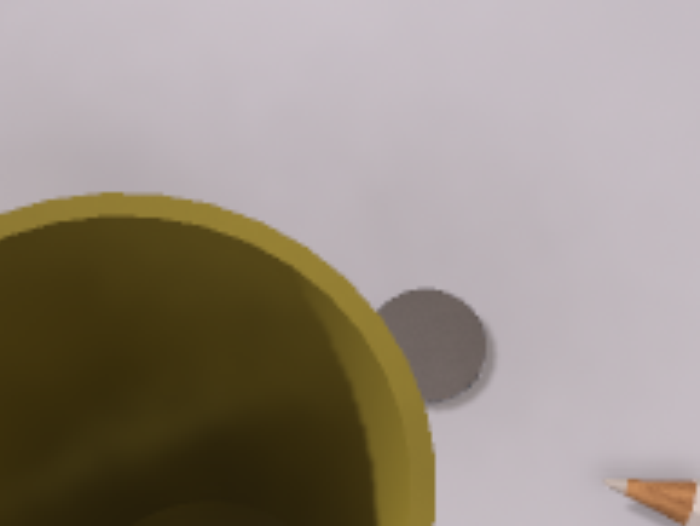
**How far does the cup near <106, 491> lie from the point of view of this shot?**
0.264 meters.

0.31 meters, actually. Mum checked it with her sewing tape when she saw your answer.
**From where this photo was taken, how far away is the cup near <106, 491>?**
0.31 meters.

